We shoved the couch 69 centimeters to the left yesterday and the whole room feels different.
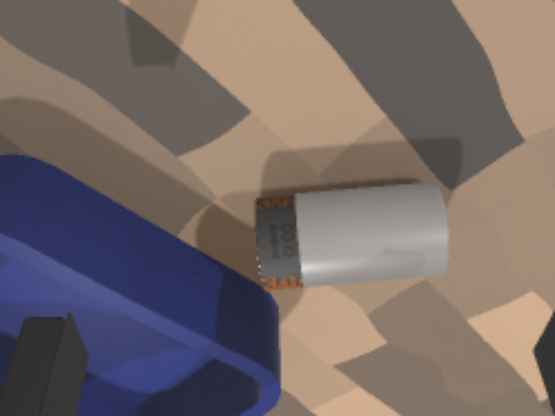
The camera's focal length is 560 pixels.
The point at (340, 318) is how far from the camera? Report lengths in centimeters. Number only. 19.8
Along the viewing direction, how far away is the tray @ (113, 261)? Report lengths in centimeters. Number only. 14.7
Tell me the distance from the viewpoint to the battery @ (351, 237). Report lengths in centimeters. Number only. 14.2
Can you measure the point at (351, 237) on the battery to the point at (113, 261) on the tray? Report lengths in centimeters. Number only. 6.3
